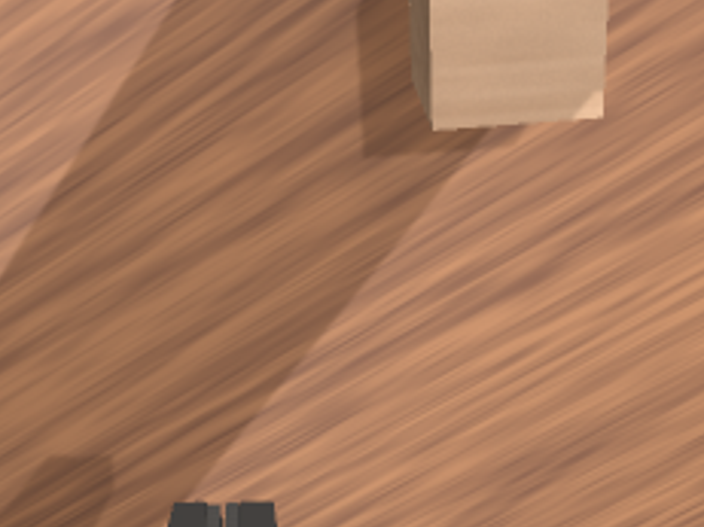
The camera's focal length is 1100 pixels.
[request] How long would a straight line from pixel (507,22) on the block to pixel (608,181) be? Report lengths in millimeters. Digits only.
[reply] 74
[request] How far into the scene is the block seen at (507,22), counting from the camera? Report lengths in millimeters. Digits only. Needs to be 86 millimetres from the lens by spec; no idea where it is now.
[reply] 228
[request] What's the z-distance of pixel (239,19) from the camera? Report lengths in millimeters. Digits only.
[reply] 261
